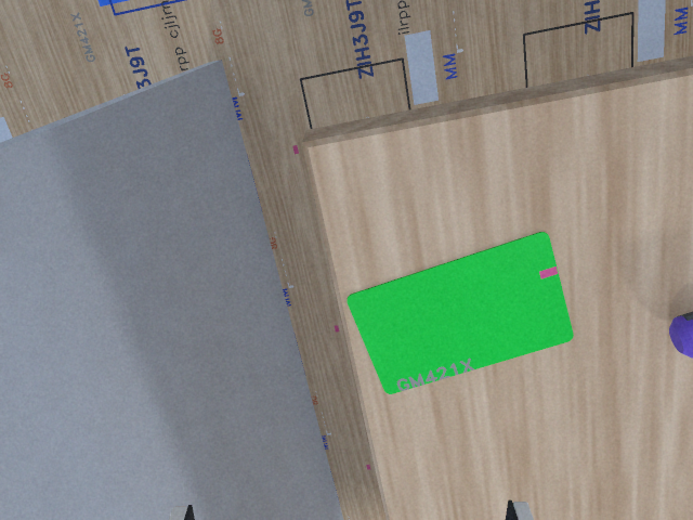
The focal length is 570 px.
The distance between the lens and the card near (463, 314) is 241 millimeters.
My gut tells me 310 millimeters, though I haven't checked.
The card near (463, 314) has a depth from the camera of 241 millimeters.
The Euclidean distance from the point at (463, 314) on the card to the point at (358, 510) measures 1033 millimeters.
